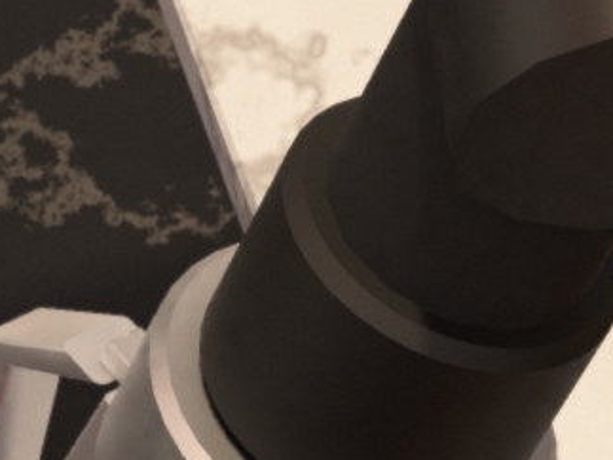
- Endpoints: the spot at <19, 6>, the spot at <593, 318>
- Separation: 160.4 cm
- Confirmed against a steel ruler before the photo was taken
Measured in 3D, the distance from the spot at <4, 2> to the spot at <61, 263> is 17.5 cm.
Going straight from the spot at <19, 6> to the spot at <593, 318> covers 160.4 cm.
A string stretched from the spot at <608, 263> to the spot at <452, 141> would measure 9.6 cm.
